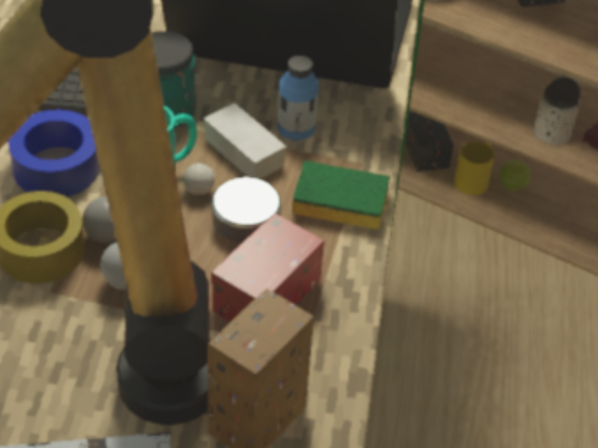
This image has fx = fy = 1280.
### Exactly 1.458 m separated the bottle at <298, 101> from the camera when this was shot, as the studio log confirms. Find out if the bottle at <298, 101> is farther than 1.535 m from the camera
no

